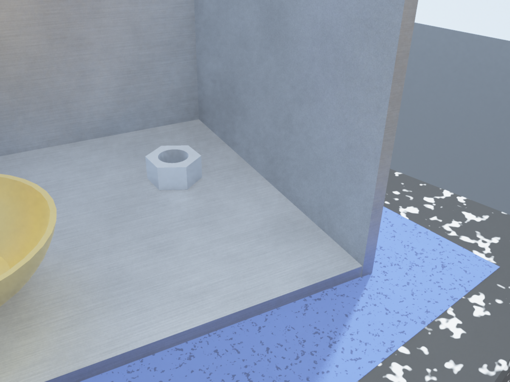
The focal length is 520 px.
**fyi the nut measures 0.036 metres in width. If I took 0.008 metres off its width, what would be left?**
0.028 metres

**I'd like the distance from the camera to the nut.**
Approximately 0.333 metres

